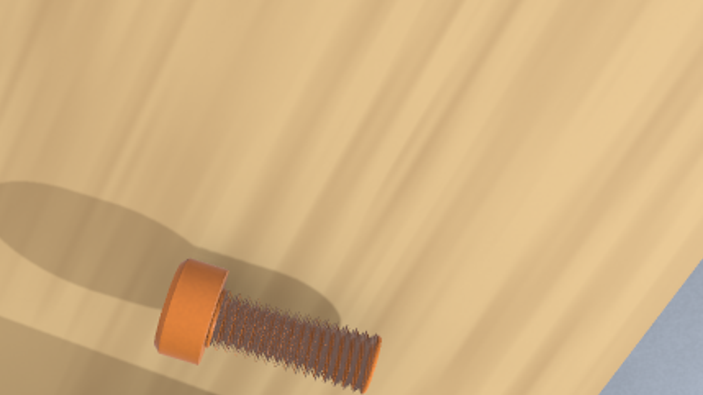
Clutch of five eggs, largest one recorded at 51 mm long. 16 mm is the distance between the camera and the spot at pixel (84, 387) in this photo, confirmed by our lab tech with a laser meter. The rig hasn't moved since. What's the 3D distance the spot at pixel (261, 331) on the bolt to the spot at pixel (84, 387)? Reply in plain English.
It's about 47 mm.

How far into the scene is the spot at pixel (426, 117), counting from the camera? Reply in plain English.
Approximately 186 mm.

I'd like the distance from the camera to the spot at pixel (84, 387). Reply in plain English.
It looks closer to 213 mm, so I'd double-check that 16 mm.

